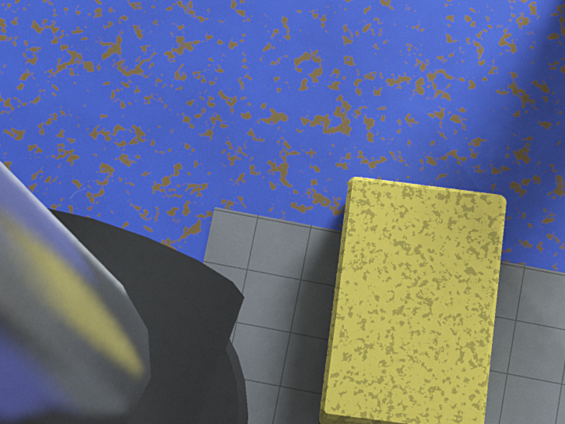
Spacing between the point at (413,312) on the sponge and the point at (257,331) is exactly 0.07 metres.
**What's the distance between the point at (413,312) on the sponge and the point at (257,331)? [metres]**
0.07 metres

